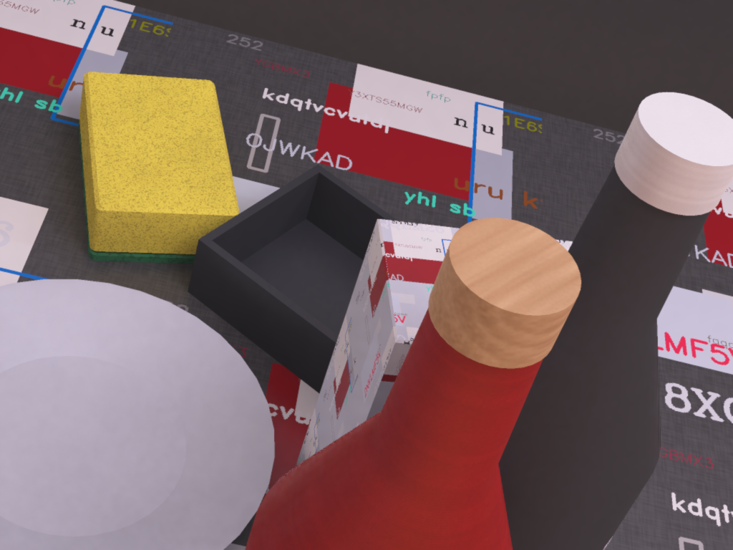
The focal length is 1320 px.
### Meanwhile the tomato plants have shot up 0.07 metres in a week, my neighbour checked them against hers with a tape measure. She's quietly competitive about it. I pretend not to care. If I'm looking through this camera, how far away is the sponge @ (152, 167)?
0.682 metres

